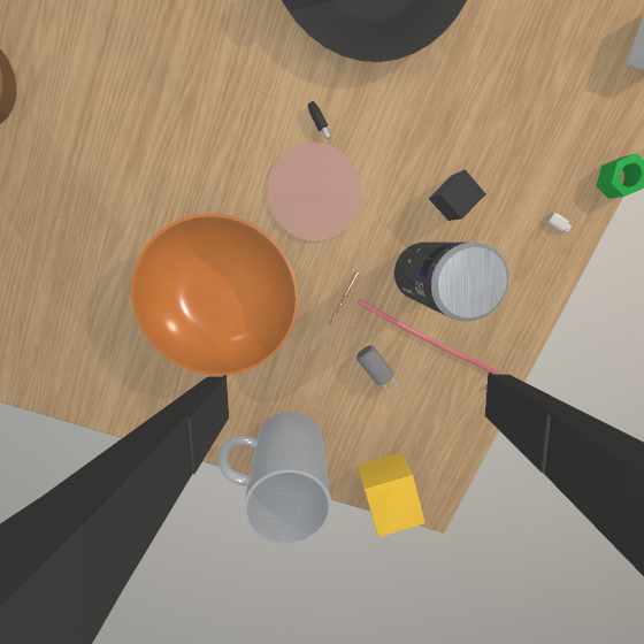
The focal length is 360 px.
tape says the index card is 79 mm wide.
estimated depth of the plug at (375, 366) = 406 mm
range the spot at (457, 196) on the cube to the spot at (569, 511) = 1566 mm
